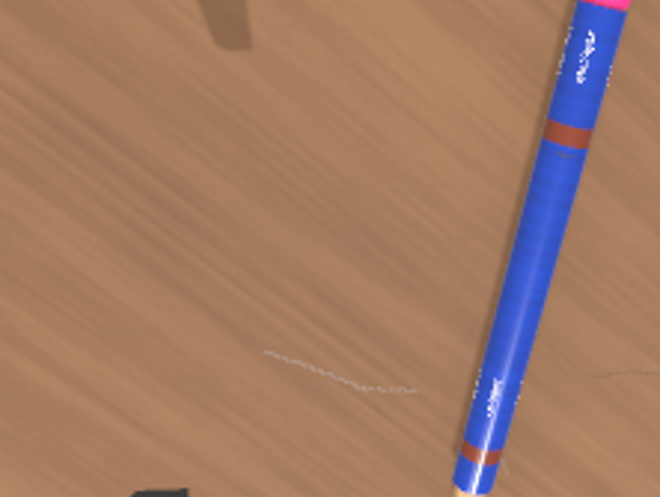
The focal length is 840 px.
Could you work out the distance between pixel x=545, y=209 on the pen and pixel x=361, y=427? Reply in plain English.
My estimate is 2.7 inches.
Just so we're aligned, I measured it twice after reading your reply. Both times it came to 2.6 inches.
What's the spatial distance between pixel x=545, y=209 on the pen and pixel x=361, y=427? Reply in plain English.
2.6 inches, going by the figure you gave.
